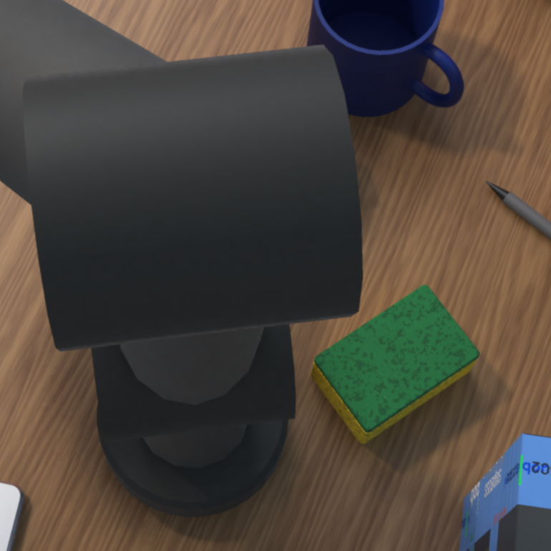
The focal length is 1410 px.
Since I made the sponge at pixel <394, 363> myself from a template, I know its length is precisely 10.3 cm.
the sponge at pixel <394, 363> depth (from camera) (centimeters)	97
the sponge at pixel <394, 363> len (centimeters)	10.3
